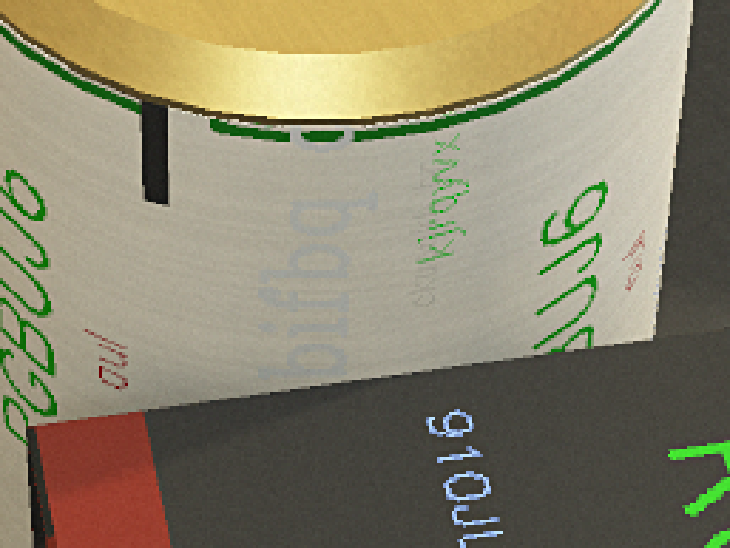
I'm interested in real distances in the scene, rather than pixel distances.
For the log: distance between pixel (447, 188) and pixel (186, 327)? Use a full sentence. The direct distance between pixel (447, 188) and pixel (186, 327) works out to 3 centimeters.
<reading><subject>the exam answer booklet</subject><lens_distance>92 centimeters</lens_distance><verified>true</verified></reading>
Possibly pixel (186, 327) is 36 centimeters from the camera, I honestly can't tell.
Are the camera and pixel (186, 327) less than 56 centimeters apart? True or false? True
